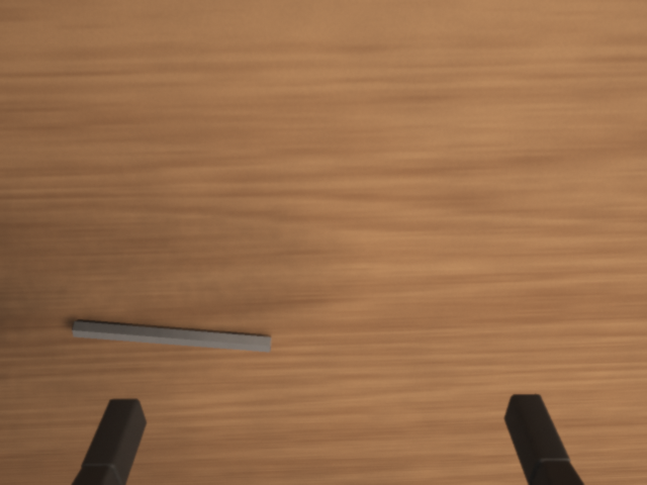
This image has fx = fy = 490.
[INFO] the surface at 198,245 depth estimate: 18.7 centimeters
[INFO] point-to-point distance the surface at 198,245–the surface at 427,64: 10.4 centimeters
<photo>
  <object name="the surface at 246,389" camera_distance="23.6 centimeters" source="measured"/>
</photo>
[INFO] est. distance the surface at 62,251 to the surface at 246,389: 10.5 centimeters
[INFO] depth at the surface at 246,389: 23.6 centimeters
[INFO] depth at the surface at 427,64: 15.1 centimeters
